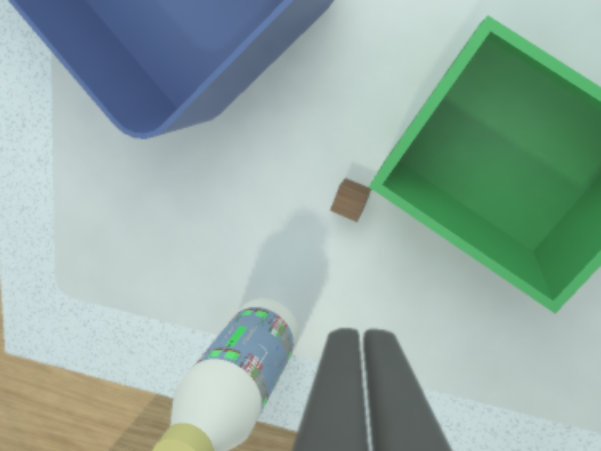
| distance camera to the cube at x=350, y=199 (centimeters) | 35.3 |
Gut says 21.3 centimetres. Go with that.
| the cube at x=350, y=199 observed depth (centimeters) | 35.3 |
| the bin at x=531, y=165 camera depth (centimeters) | 33.4 |
